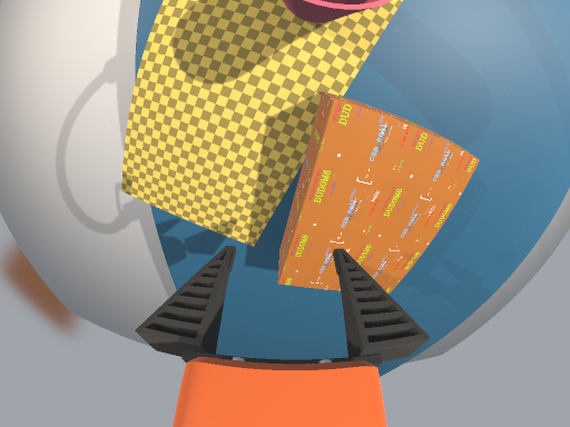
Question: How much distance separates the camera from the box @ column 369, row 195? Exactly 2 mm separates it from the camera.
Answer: 2 mm can't be right. It looks like about 183 mm.

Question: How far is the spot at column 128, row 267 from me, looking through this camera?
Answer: Roughly 1735 mm.

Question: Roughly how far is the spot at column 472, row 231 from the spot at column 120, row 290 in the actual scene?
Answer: Roughly 2994 mm.

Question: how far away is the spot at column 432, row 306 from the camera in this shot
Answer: Roughly 425 mm.

